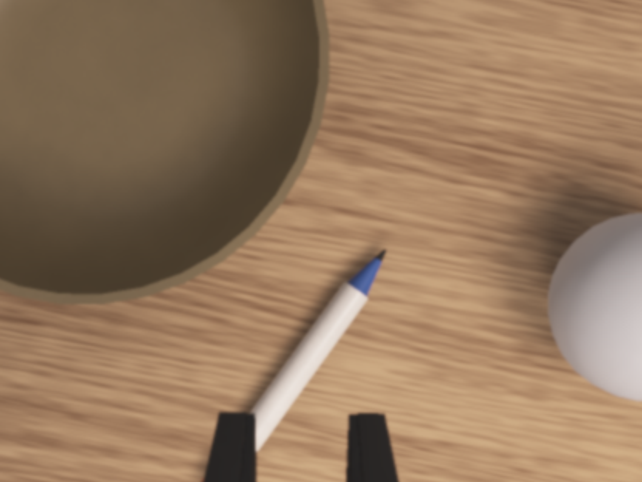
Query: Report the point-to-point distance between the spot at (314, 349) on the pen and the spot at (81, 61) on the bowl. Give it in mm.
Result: 122
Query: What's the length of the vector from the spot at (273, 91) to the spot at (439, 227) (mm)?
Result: 71
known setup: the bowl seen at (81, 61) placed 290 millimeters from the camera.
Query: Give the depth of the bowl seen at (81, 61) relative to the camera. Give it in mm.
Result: 290
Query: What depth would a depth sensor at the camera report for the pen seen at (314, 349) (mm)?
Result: 287
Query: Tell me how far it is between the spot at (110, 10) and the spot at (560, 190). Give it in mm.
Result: 163
